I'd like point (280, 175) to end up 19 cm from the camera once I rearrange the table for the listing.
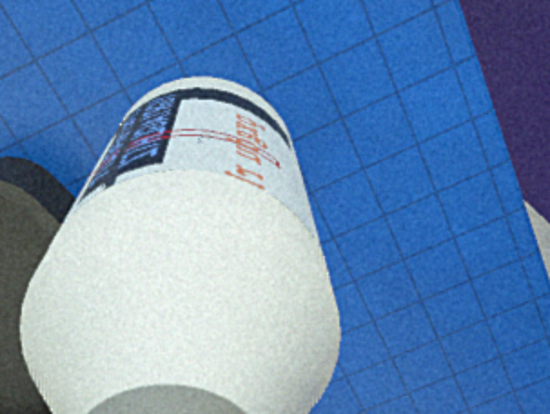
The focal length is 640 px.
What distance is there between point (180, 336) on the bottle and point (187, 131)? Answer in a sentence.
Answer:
Point (180, 336) on the bottle and point (187, 131) are 6.3 cm apart.
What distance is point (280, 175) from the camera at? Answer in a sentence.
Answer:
The range from the camera to point (280, 175) is 14.5 cm.
